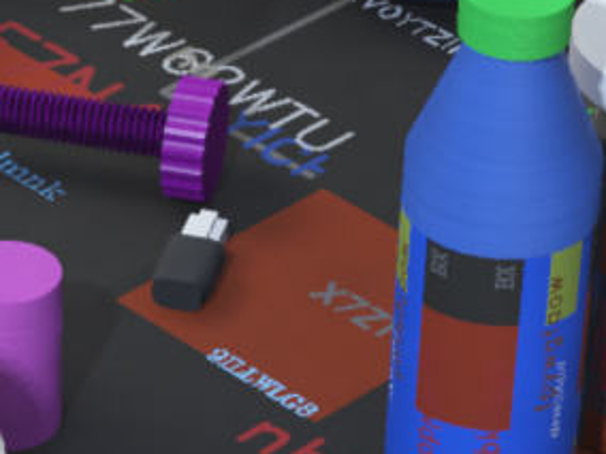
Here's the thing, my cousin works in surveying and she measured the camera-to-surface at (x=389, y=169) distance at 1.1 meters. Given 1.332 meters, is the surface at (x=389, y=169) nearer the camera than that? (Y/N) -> Y.
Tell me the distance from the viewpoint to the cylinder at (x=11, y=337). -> 0.971 meters.
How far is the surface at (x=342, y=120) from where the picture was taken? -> 1.119 meters.
